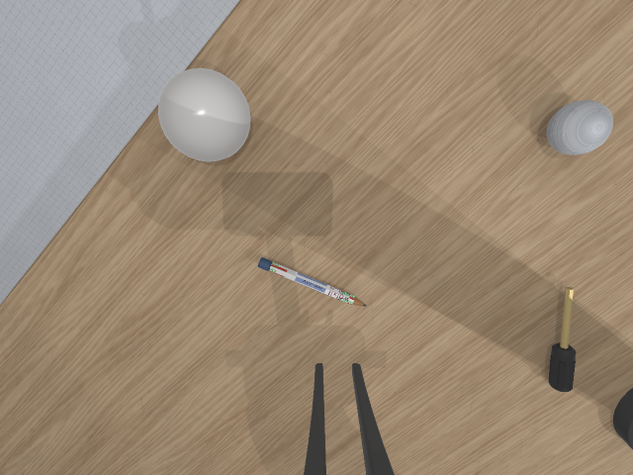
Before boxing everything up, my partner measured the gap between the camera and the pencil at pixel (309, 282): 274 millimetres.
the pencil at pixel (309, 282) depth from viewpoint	274 millimetres.
